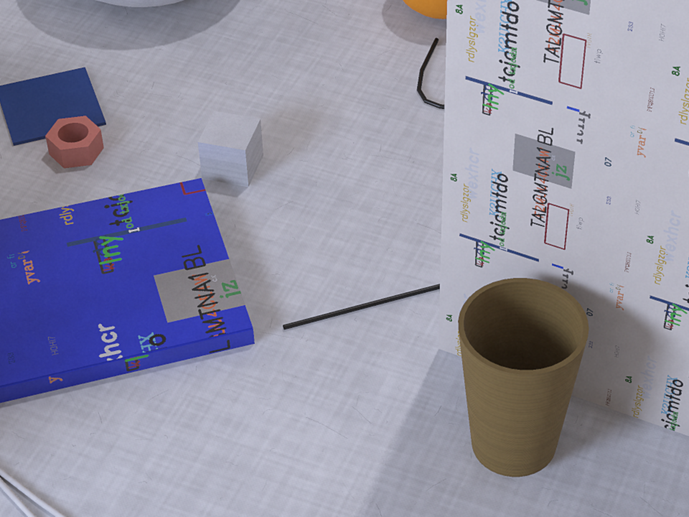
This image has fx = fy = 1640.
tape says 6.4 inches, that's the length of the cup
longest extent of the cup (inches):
6.4
